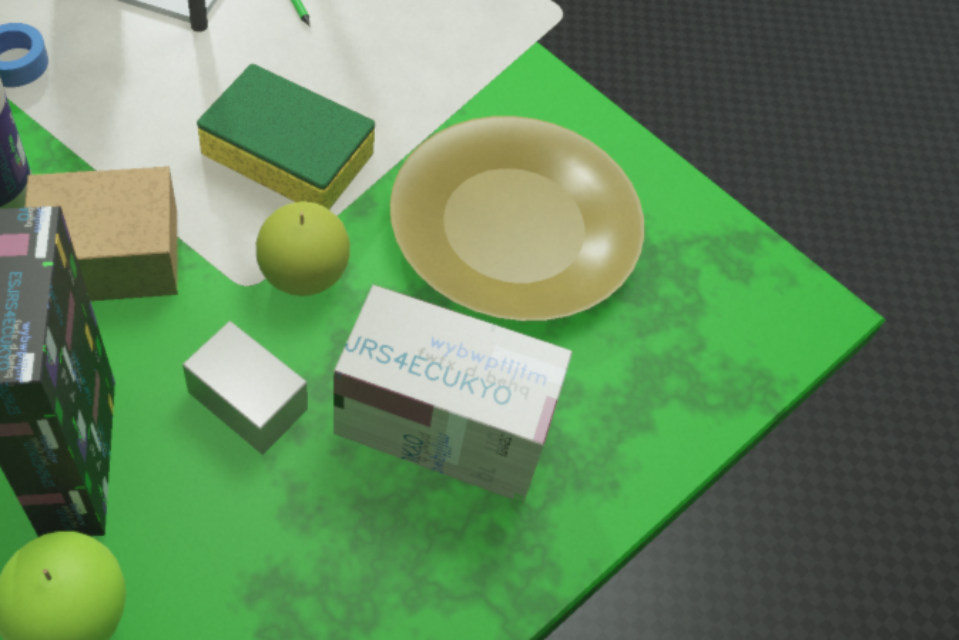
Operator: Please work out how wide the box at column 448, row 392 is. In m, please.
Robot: 0.116 m
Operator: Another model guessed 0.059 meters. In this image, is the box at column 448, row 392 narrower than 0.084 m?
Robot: no
